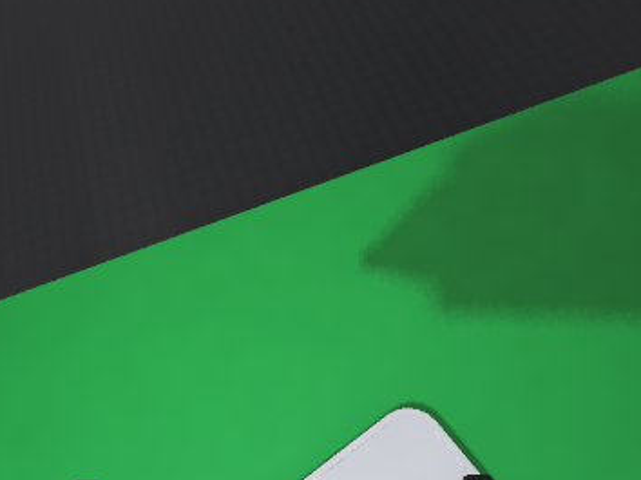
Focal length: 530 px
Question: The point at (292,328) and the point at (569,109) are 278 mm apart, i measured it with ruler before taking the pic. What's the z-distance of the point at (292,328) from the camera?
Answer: 372 mm

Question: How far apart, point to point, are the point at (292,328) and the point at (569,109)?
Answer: 278 mm

